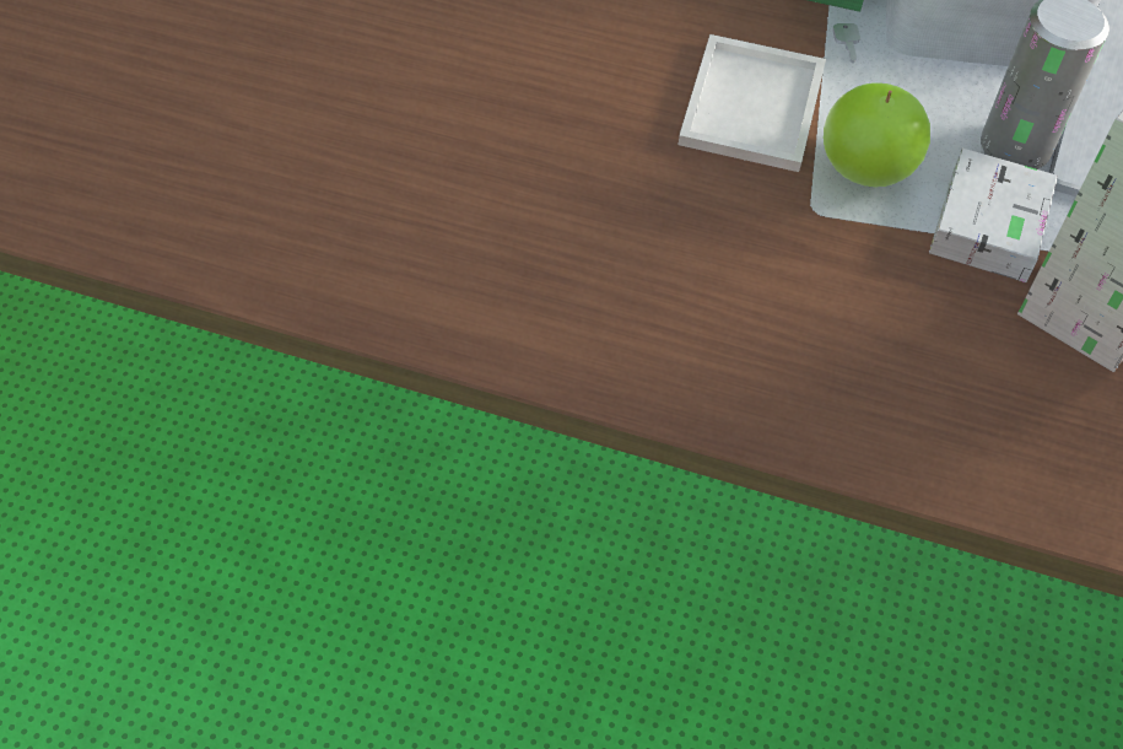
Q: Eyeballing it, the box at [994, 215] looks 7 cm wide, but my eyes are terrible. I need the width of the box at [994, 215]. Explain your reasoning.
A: Distance from the camera ≈ 106.2 cm
Edge pixels: (944, 200), (1044, 229)
Apparent span = √((1044 − 944)² + (229 − 200)²) = 104 px
Focal length ≈ 1510 px
Actual span = distance from the camera × apparent span ÷ focal length = 106.2 × 104 ÷ 1510 = 7.3 cm
